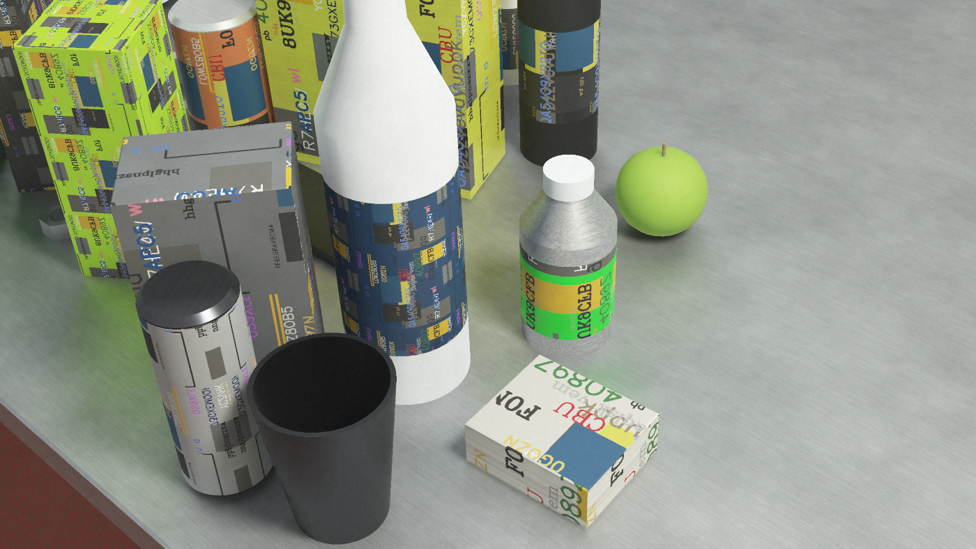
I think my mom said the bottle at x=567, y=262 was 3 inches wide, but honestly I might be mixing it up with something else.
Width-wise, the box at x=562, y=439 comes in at 4 inches.
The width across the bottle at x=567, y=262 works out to 2 inches.
